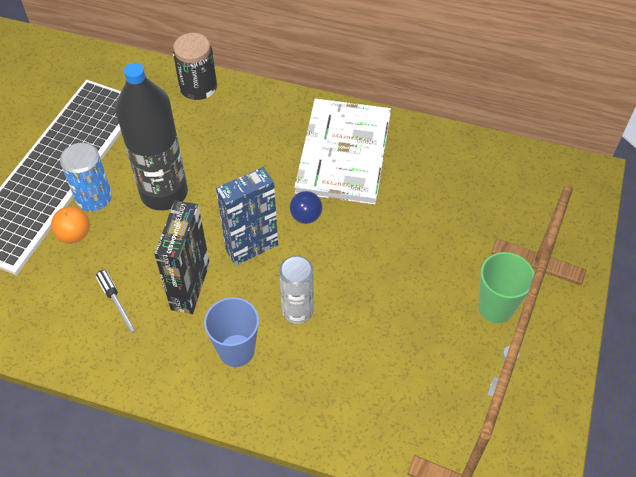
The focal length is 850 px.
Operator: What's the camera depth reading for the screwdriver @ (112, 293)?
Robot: 1.42 metres
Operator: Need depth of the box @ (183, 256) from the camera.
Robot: 1.29 metres
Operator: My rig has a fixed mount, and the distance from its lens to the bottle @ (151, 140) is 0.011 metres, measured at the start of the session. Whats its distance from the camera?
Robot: I think there's been a mix-up: it looks like 1.37 metres, not 0.011 metres.
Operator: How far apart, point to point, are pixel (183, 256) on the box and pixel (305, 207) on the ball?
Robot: 0.27 metres
